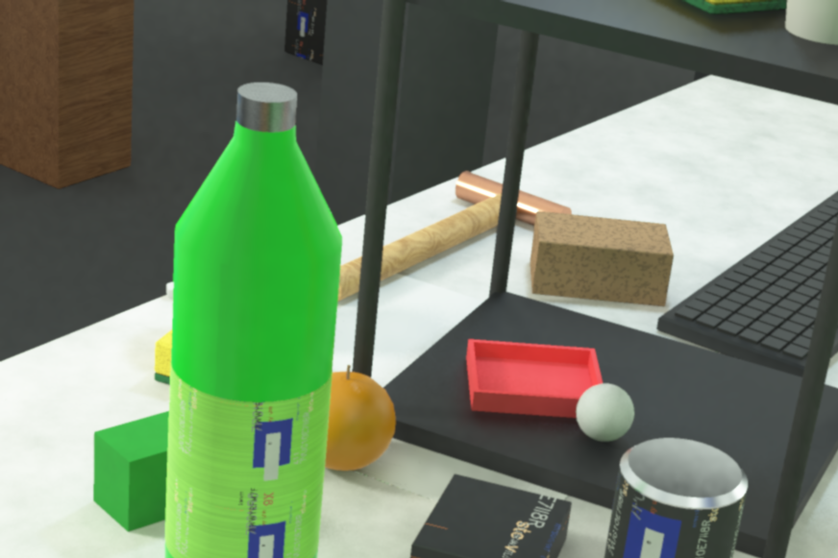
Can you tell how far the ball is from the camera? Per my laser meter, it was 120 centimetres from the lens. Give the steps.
Depth: about 120.0 cm, as given
There's nothing to calculate: the depth is 120.0 cm.
